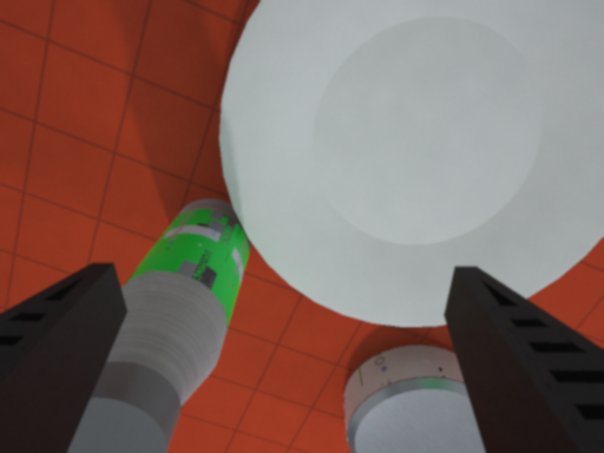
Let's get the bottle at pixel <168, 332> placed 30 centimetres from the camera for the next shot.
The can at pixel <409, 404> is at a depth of 23 centimetres.
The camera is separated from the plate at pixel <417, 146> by 20 centimetres.
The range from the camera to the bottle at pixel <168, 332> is 13 centimetres.
